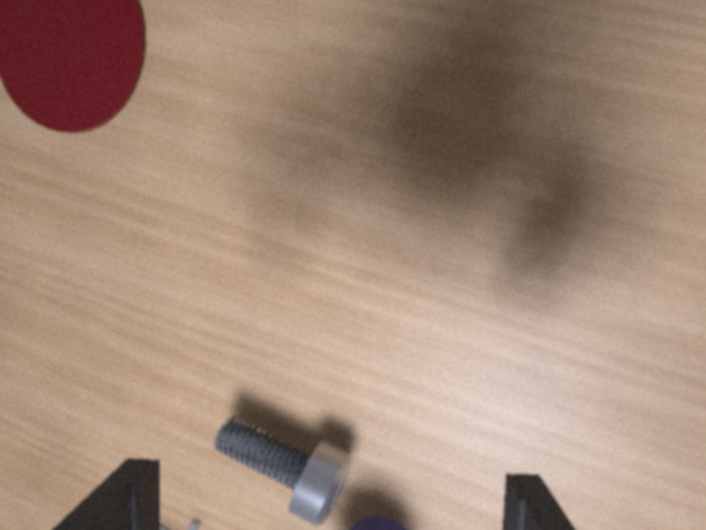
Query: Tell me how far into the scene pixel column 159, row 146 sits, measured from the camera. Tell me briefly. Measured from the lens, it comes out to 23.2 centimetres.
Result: According to the information above, 23.2 centimetres.
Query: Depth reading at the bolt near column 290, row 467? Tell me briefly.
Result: Depth: 20.8 centimetres.
